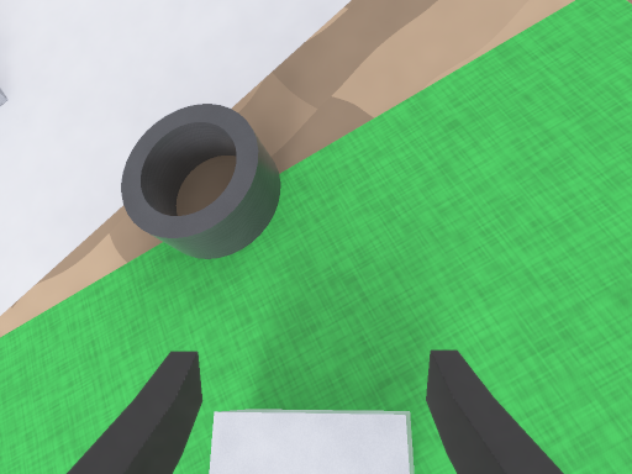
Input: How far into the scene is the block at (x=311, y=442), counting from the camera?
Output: 21.7 centimeters.
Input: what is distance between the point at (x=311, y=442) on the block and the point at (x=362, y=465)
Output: 2.8 centimeters.
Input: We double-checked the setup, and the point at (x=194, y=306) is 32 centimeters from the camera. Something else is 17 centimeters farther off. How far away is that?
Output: 49 centimeters.
